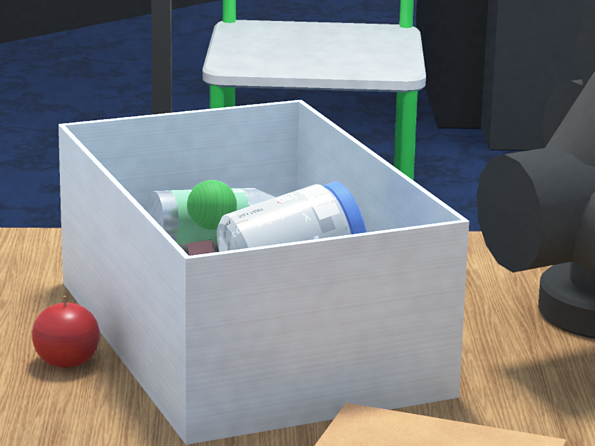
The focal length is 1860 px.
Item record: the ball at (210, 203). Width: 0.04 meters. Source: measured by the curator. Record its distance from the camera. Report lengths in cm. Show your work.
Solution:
True size = 4.0 cm (as stated)
Opposite edges: (192, 220), (228, 186)
Apparent size = √((228 − 192)² + (220 − 186)²) = 50 px
Depth = focal length × true size ÷ apparent size = 1860 × 4.0 ÷ 50 = 148.8 cm
